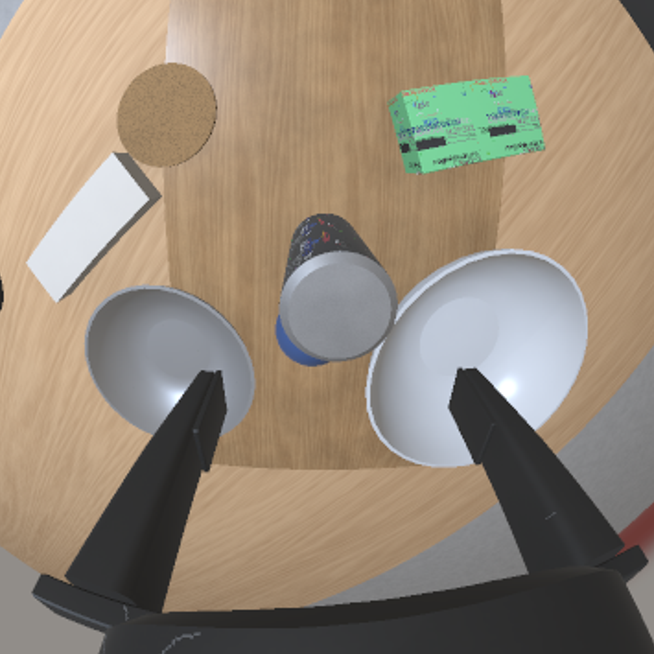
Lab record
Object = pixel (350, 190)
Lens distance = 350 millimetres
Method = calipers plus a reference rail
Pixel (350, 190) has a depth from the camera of 350 millimetres.
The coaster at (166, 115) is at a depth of 296 millimetres.
